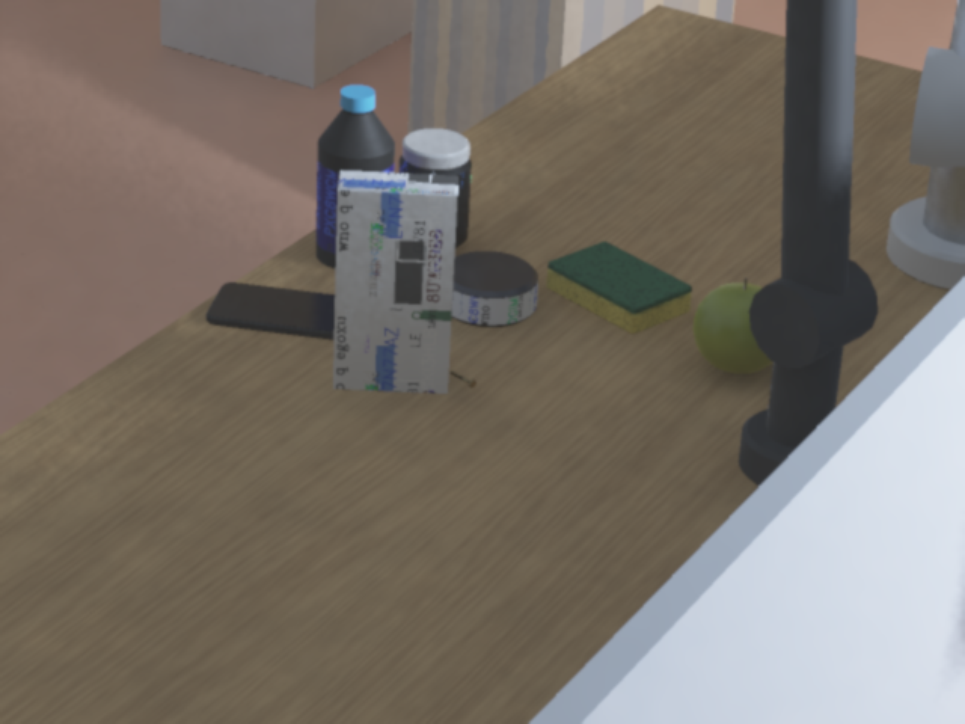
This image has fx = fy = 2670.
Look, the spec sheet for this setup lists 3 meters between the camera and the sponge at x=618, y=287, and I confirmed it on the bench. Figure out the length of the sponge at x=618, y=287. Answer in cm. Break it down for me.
Depth = 300.0 cm (as stated)
Opposite edges: (561, 256), (674, 317)
Size in pixels = sqrt((674 - 561)^2 + (317 - 256)^2) = 128 px
Physical size = depth * size in pixels / focal length = 300.0 * 128 / 2670 = 14.4 cm
